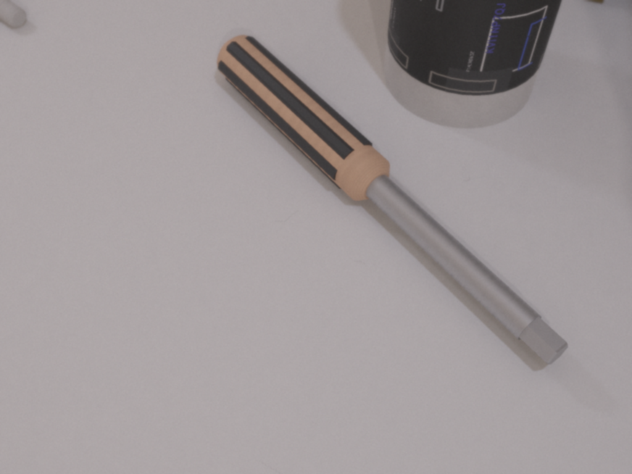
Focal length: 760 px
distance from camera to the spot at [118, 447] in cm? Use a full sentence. The distance from the camera to the spot at [118, 447] is 18.9 cm.
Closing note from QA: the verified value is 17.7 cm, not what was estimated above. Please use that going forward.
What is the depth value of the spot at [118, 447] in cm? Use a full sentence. The spot at [118, 447] has a depth from the camera of 17.7 cm.
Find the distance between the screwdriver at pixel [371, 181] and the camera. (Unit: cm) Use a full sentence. The distance from the camera to the screwdriver at pixel [371, 181] is 21 cm.
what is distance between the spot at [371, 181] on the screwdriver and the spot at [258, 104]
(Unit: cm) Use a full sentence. The Euclidean distance from the spot at [371, 181] on the screwdriver to the spot at [258, 104] measures 4.6 cm.
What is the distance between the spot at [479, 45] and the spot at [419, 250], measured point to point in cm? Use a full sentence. The direct distance between the spot at [479, 45] and the spot at [419, 250] works out to 6 cm.
